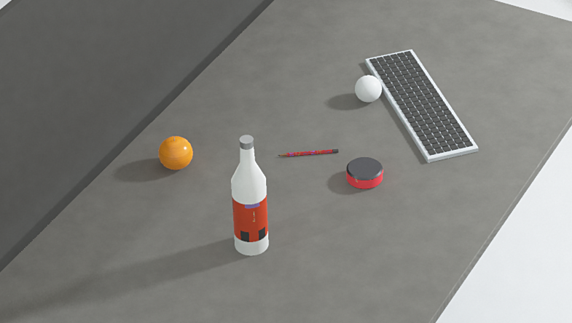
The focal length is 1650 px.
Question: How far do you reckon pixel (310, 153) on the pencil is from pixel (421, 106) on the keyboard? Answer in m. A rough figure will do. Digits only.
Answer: 0.3

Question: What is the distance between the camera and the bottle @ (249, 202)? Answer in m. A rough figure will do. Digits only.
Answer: 3.6

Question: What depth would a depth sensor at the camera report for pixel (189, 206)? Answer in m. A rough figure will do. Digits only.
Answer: 3.8

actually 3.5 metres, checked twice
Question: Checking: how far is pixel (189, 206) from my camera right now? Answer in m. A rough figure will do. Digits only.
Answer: 3.5

